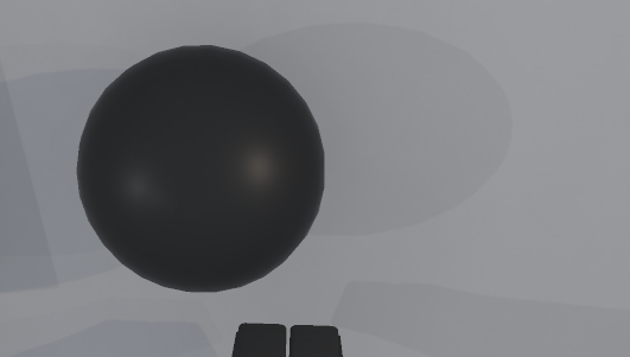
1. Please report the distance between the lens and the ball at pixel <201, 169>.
Roughly 10 cm from the viewpoint.
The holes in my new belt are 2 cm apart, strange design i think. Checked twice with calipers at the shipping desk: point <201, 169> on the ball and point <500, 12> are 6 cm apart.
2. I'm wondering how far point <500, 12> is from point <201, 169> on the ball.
I get 6 cm.
